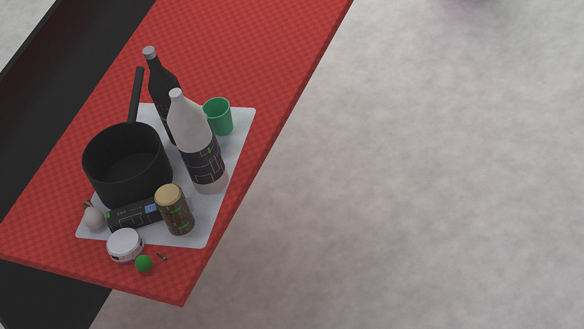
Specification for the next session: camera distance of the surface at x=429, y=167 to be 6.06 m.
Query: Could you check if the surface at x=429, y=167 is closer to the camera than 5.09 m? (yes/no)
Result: Yes
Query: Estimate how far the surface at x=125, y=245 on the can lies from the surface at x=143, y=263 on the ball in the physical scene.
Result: 0.08 m
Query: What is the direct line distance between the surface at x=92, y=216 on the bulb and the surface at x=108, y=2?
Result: 0.8 m
